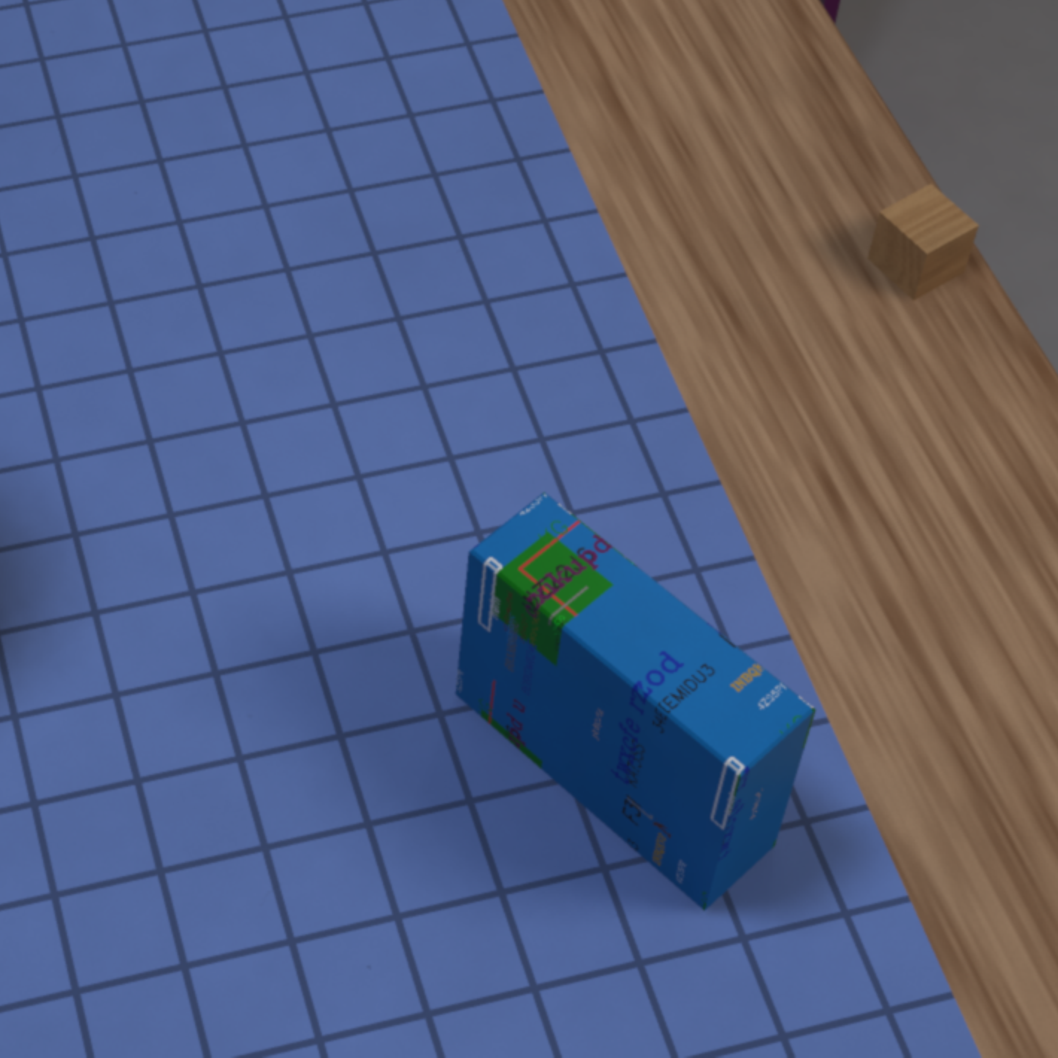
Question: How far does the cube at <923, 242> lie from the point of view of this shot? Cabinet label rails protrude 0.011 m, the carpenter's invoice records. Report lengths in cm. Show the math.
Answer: Actual size: about 3.1 cm
Edges: (886, 209), (959, 275)
Size in pixels = sqrt((959 - 886)^2 + (275 - 209)^2) = 98 px
Focal length: about 2540 px
Distance from the camera = focal length * actual size / size in pixels = 2540 * 3.1 / 98 = 80.3 cm
